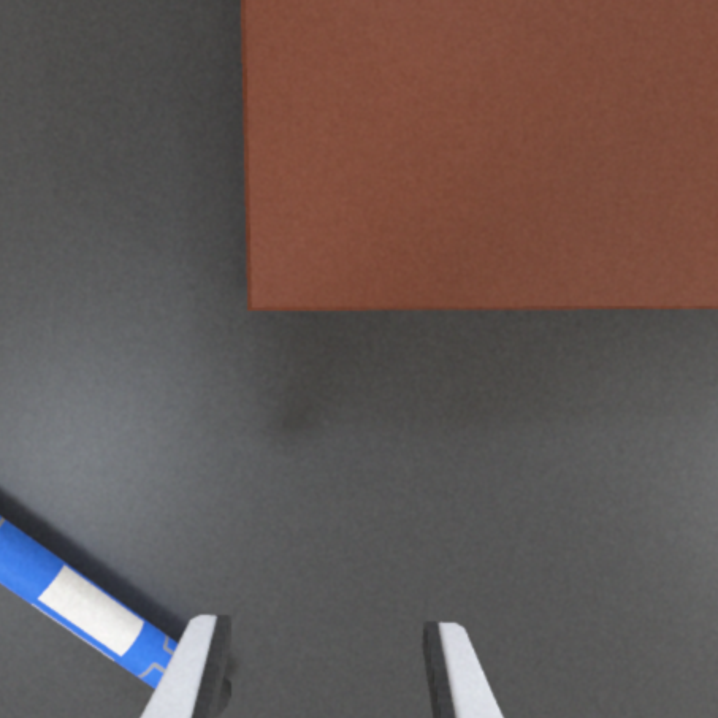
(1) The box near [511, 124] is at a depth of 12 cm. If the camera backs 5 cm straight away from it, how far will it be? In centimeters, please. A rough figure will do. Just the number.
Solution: 17
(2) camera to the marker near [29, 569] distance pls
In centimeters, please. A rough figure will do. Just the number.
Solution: 14
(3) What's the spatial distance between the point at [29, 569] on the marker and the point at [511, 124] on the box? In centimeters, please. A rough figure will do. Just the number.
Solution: 14
